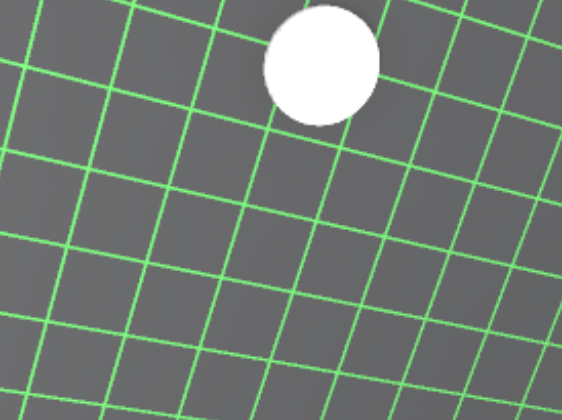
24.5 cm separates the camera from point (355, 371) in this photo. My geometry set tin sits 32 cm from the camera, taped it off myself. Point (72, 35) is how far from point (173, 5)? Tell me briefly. 1.7 cm
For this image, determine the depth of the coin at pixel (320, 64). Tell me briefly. Depth: 22.2 cm.
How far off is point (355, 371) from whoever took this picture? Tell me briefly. It's 24.5 cm, as stated.
